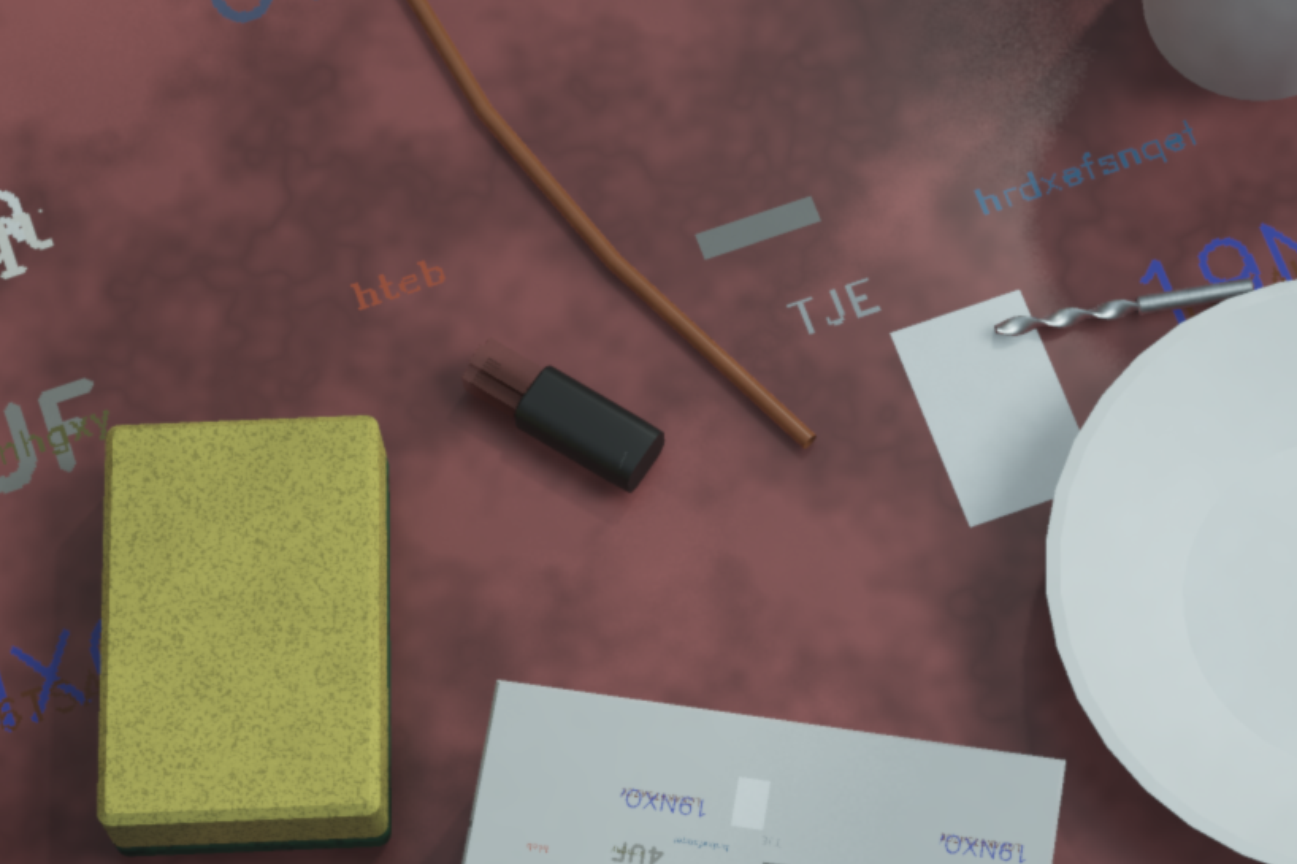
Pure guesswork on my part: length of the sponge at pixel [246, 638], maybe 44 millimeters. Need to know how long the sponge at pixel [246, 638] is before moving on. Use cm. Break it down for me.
Depth: about 79.4 cm
Endpoints: (241, 421), (244, 851)
Size in the image = sqrt((244 - 241)^2 + (851 - 421)^2) = 430 px
Focal length: about 3690 px
Actual size = depth * size in the image / focal length = 79.4 * 430 / 3690 = 9.3 cm
